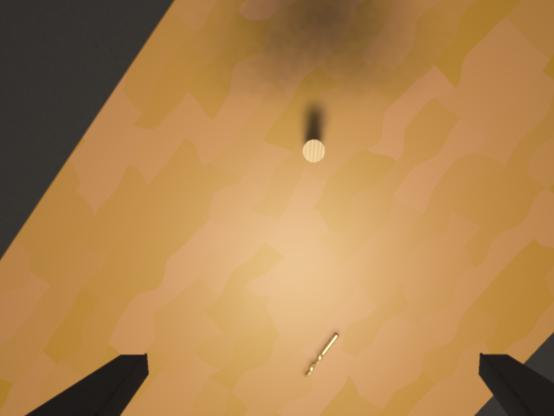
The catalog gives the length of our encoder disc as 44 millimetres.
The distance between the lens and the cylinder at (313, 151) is 320 millimetres.
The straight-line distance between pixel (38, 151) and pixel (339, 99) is 1199 millimetres.
